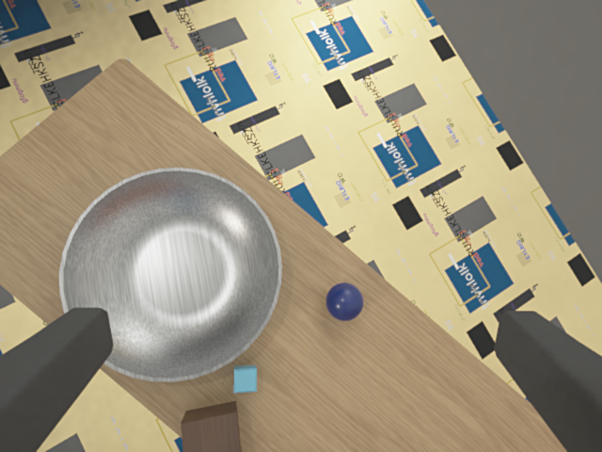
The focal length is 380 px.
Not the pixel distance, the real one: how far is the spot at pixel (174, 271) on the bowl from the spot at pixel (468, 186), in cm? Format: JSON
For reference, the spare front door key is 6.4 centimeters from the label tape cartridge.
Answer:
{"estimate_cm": 33.3}
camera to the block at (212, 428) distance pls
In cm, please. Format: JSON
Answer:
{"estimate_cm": 30.3}
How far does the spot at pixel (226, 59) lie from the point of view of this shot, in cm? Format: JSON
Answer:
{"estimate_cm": 40.9}
